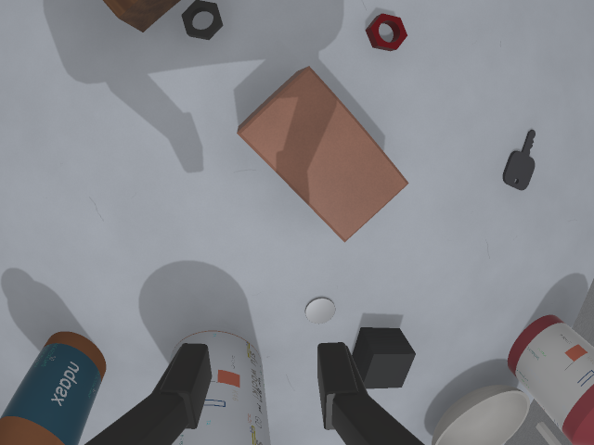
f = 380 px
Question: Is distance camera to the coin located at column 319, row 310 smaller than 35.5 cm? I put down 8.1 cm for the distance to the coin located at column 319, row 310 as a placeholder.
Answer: Yes

